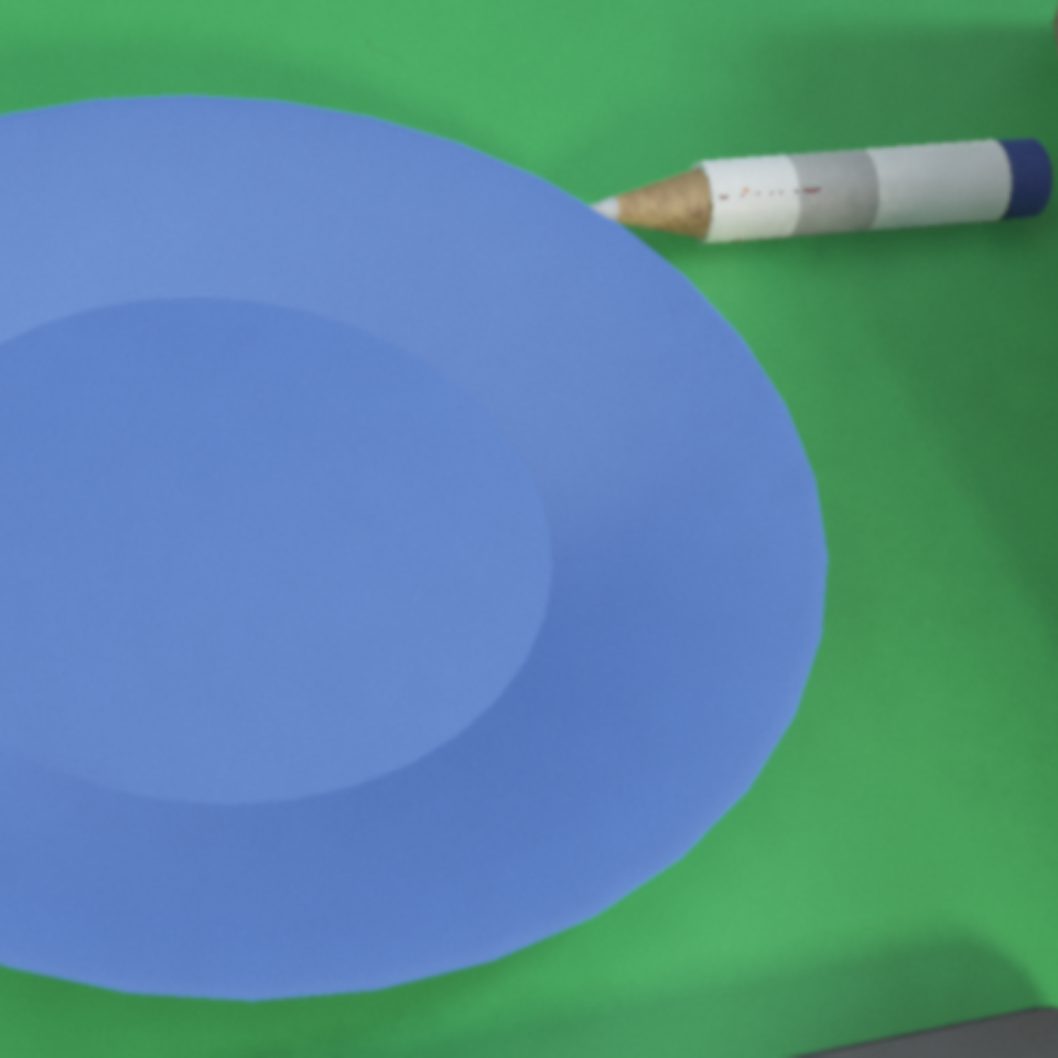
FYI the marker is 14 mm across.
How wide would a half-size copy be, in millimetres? 7 mm
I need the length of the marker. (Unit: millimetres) Approx. 83 mm
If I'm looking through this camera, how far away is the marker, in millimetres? Approx. 475 mm
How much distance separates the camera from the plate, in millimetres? Approx. 423 mm
